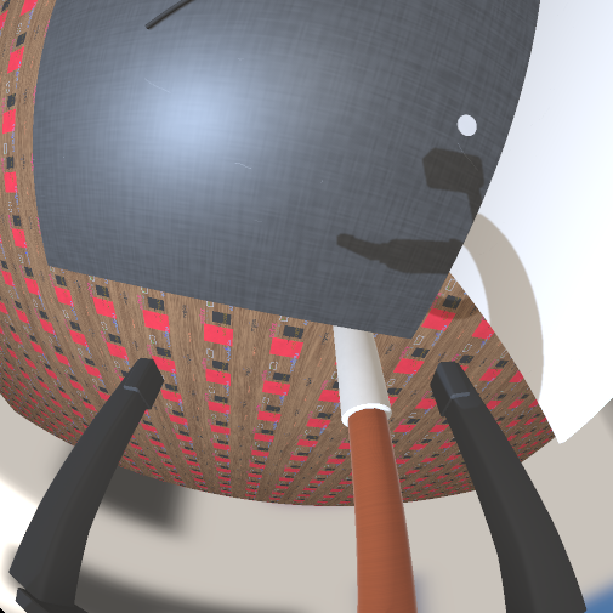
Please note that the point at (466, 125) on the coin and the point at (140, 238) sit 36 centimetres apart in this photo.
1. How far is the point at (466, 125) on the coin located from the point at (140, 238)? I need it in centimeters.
36
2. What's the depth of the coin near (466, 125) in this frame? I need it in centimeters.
19
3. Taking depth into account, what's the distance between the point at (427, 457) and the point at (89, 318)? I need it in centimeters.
293
